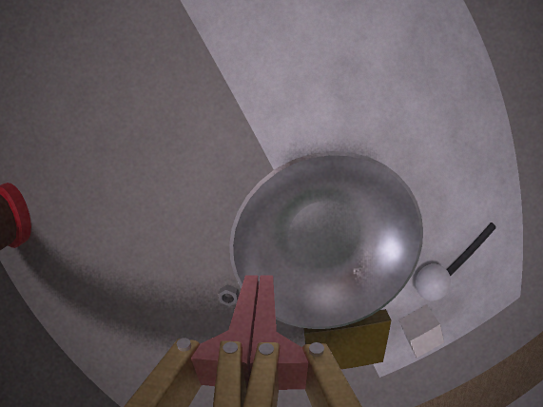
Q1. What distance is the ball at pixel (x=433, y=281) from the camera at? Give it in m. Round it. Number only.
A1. 0.23

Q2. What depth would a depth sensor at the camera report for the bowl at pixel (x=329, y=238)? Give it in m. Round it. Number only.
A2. 0.25

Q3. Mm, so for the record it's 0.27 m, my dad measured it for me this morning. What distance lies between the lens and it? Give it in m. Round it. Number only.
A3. 0.27

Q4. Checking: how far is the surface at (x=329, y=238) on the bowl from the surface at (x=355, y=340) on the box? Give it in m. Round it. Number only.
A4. 0.14

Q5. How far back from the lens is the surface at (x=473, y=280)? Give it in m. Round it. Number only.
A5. 0.29

